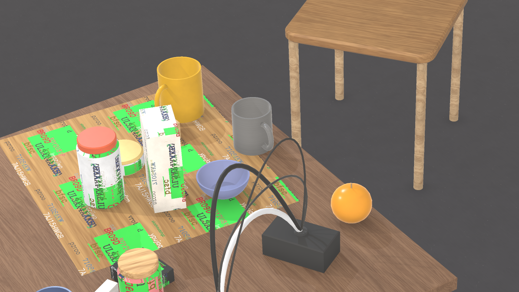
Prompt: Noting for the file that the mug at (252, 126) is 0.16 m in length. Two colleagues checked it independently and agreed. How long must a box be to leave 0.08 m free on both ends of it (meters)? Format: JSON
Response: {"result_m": 0.32}

